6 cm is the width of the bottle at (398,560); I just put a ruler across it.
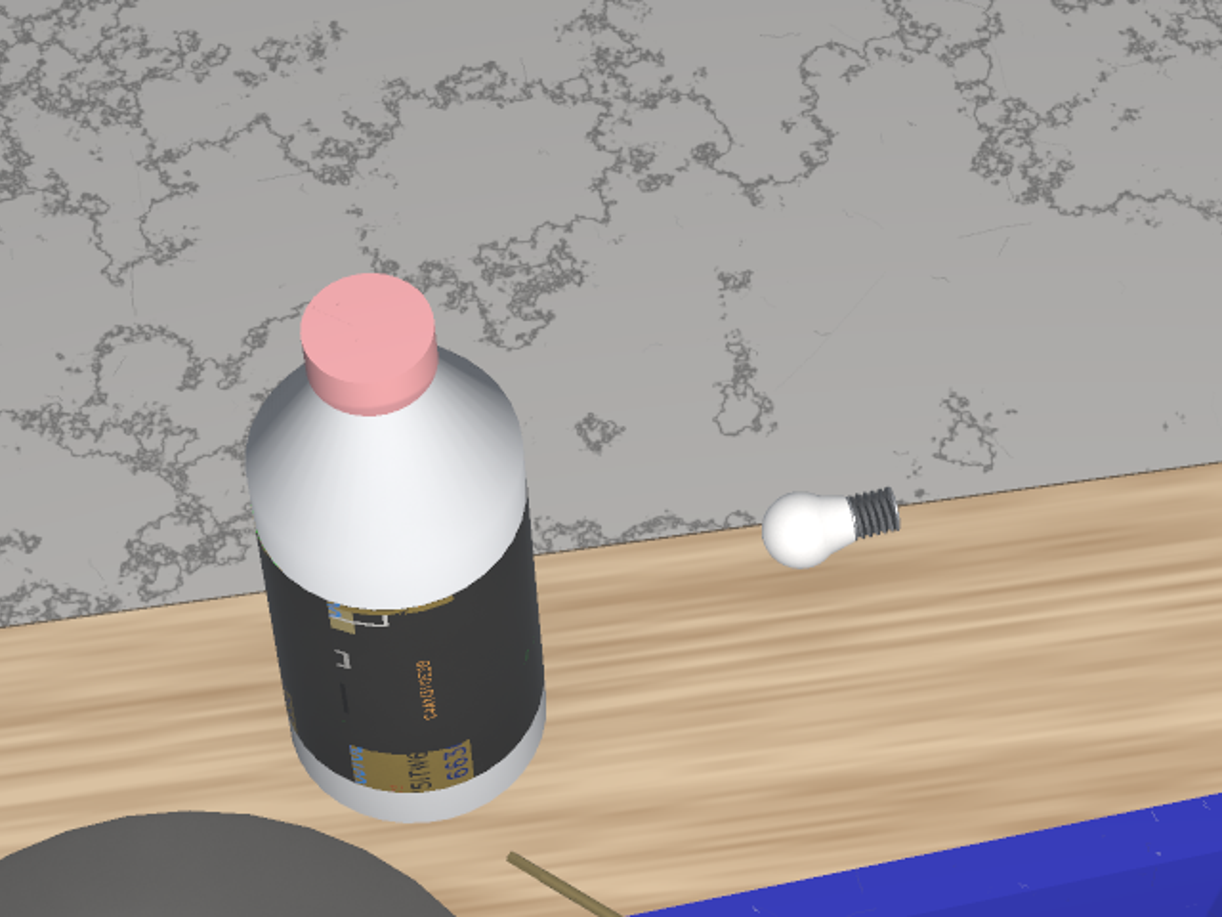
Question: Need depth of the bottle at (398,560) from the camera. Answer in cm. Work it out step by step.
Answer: True size = 6.0 cm (your figure)
Edge pixels: (262, 570), (529, 525)
Apparent size = sqrt((529 - 262)**2 + (570 - 525)**2) = 271 px
Focal length ~ 5160 px
Depth = focal length * true size / apparent size = 5160 * 6.0 / 271 = 114.2 cm
